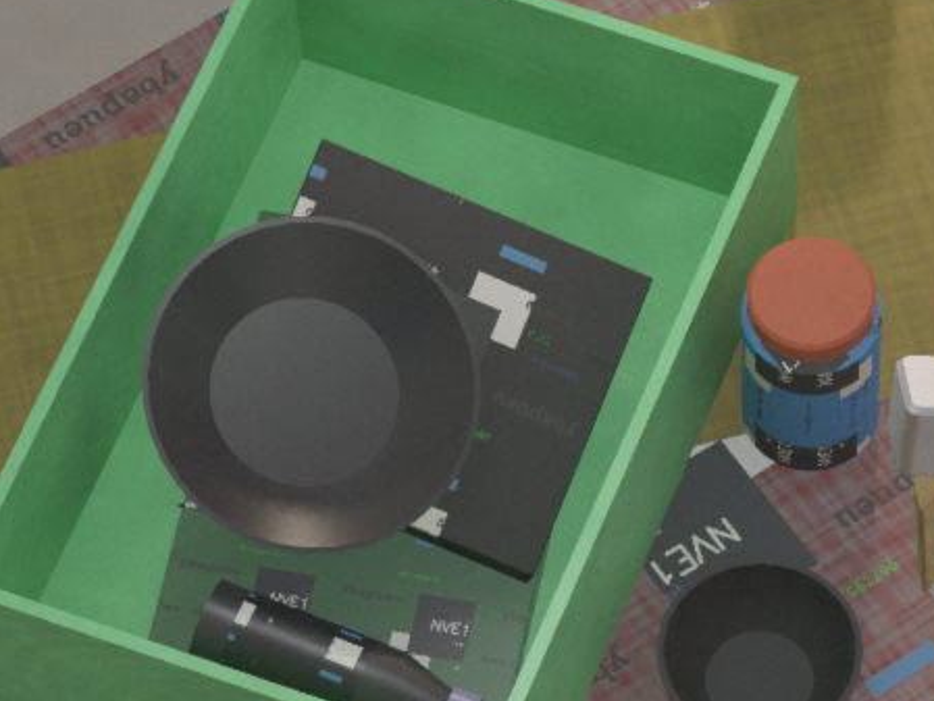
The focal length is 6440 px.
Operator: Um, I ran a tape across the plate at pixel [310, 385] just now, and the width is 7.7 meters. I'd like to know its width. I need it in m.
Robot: I think there's been a mix-up: it looks like 0.15 meters, not 7.7 meters.
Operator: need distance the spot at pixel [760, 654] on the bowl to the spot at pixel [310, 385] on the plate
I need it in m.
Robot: approx 0.24 meters
